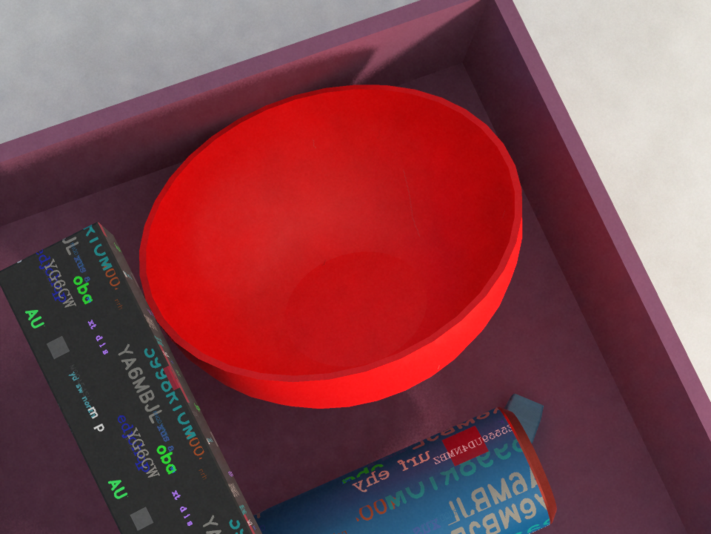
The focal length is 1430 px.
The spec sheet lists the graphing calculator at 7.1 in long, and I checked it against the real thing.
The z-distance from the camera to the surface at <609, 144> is 27.7 in.
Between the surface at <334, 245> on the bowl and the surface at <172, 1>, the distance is 5.8 in.
